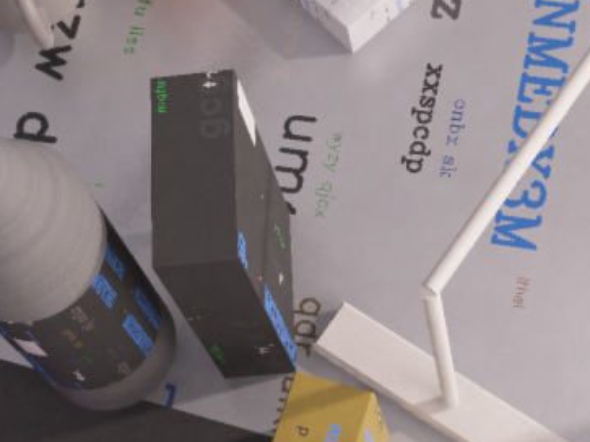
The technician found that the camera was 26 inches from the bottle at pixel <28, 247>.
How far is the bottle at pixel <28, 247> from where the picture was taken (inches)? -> 26 inches
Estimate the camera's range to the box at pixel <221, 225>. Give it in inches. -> 27 inches
